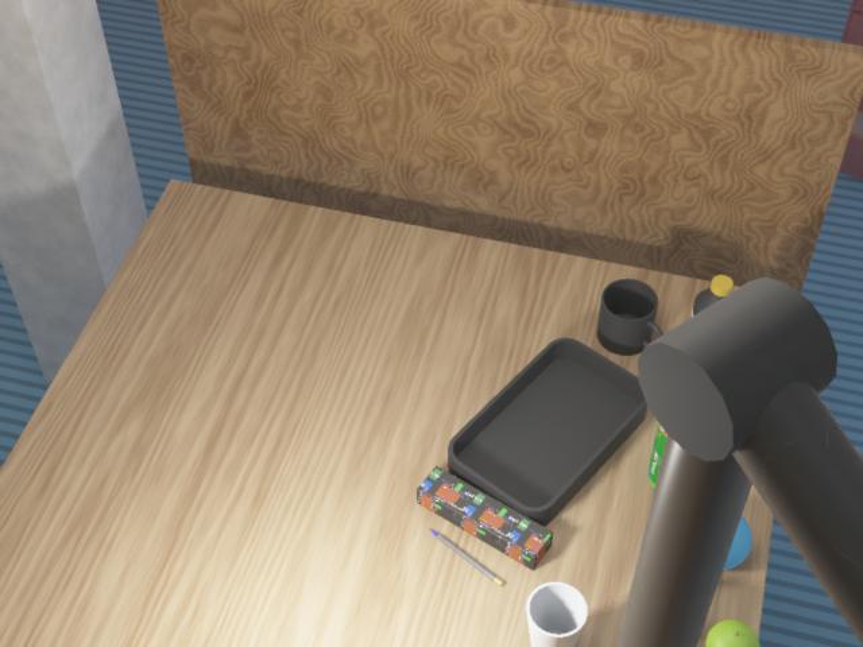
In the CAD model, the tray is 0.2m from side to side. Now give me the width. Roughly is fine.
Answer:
0.2m.
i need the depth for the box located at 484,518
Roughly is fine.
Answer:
1.9m.
